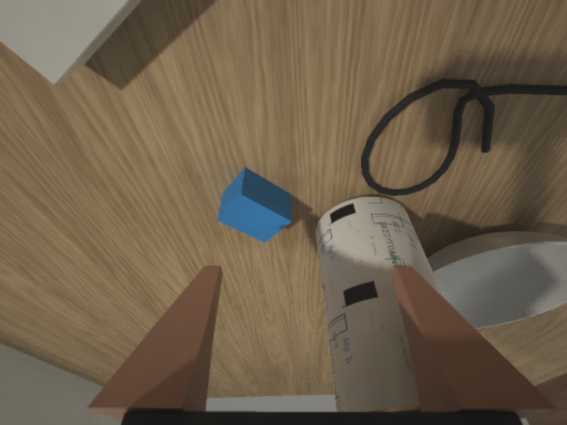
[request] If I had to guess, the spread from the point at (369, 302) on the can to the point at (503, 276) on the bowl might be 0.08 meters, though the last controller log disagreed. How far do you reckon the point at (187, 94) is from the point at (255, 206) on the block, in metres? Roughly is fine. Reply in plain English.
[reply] In the real scene, the point at (255, 206) on the block and the point at (187, 94) are separated by 0.07 meters, point to point.
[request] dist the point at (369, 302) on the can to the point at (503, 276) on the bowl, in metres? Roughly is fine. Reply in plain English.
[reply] The point at (369, 302) on the can and the point at (503, 276) on the bowl are 0.2 meters apart.
